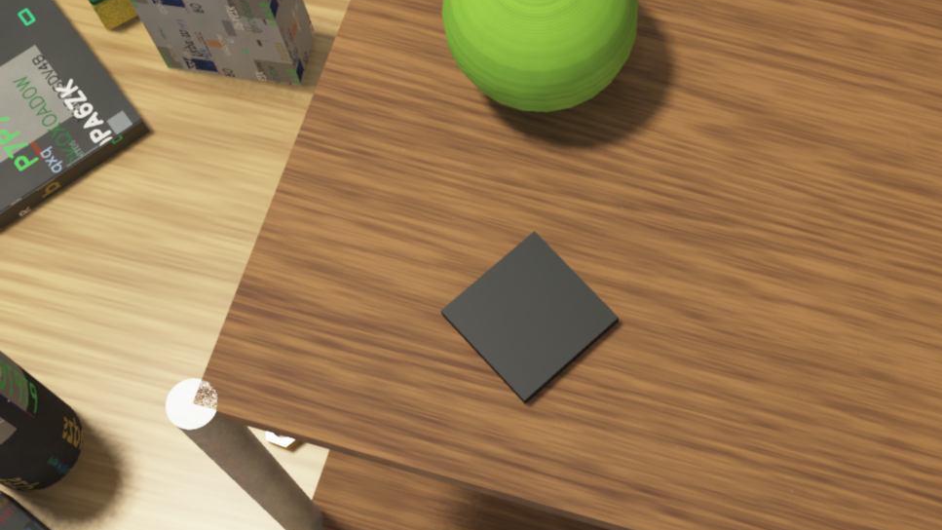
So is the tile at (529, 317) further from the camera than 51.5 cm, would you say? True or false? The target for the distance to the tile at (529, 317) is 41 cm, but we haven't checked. True
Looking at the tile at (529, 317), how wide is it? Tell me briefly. I'd estimate 4.8 cm.
